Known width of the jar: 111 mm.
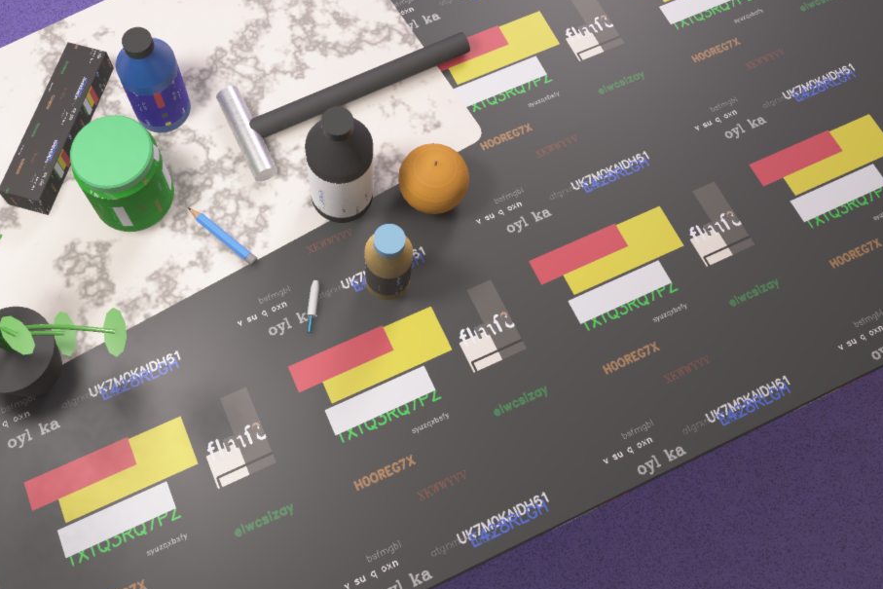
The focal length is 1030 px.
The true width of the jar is 111 mm.
